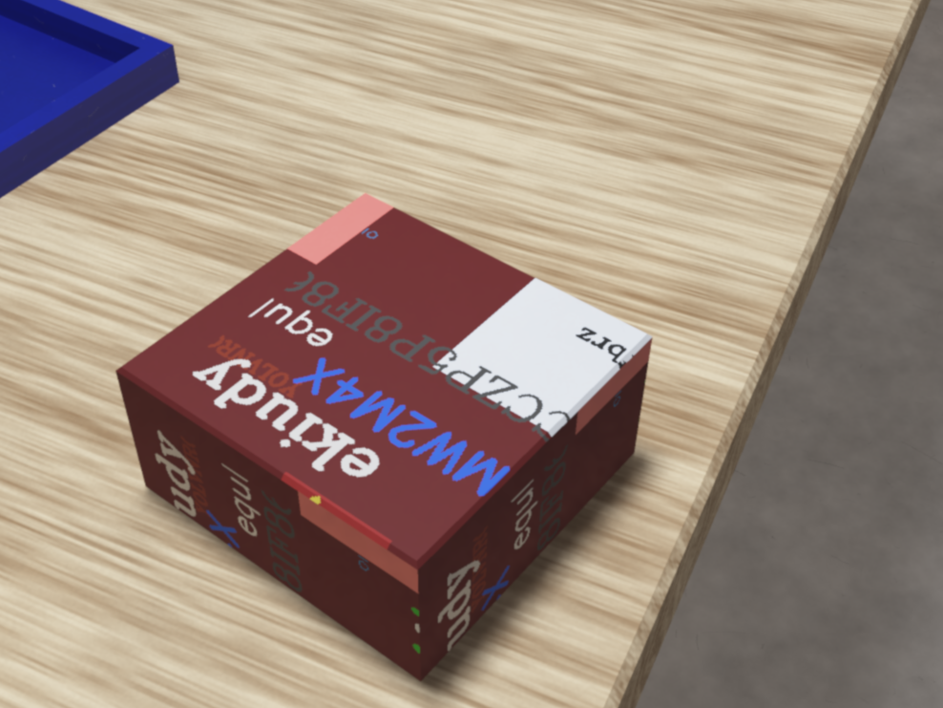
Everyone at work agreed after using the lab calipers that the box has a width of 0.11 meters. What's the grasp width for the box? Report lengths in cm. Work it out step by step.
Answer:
Actual size ≈ 11.0 cm (given)
So the width is 11.0 cm.
